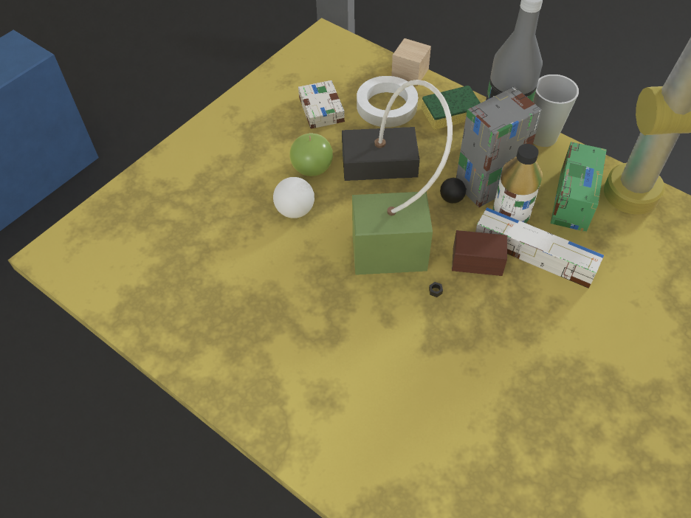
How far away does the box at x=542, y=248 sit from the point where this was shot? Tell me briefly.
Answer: Maybe 1065 mm.
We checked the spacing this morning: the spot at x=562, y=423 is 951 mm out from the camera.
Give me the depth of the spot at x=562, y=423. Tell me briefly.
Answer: 951 mm.
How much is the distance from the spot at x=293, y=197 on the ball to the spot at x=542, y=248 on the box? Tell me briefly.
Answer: 395 mm
